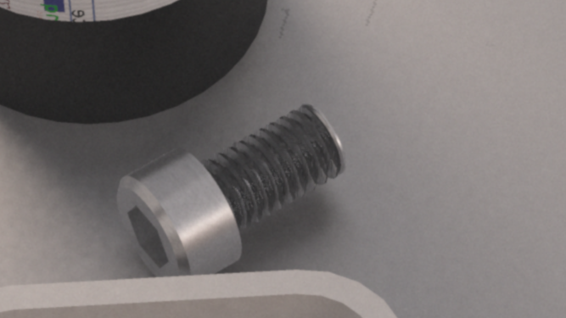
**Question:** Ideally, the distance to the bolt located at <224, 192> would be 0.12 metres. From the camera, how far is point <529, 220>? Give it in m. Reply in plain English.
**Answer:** The camera is 1.1 m from point <529, 220>.

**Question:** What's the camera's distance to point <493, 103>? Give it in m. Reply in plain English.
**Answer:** 1.123 m.

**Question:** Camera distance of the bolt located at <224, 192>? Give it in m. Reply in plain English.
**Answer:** Roughly 1.078 m.

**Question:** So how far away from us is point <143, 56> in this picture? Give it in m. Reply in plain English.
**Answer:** Its depth is about 1.104 m.

